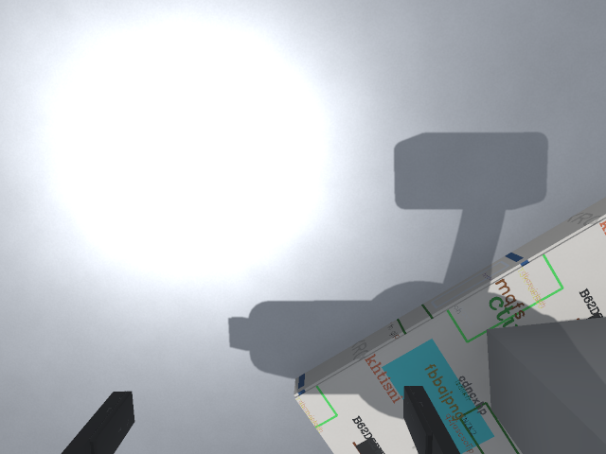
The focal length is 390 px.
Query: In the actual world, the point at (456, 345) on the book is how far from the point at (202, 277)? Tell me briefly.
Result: It comes to 10.7 cm.
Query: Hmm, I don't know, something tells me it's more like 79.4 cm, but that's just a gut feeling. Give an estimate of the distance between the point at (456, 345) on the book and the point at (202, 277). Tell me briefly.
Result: They're about 10.7 cm apart.
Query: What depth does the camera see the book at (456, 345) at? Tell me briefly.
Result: Looks like 15.1 cm.
